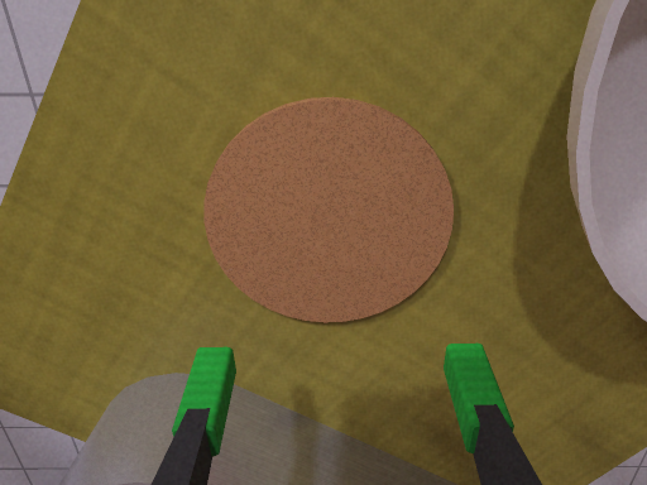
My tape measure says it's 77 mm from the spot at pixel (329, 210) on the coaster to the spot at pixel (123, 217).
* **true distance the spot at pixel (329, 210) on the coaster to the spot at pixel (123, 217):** 77 mm.
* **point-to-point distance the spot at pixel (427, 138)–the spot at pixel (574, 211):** 63 mm.
